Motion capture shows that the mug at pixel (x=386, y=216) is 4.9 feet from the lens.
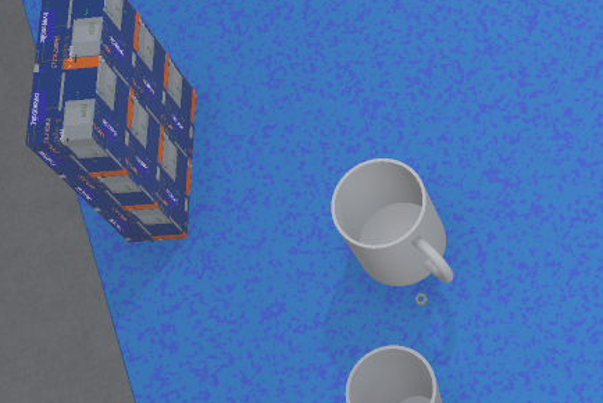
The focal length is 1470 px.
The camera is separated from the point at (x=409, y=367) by 4.4 feet.
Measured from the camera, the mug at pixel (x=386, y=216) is 4.9 feet away.
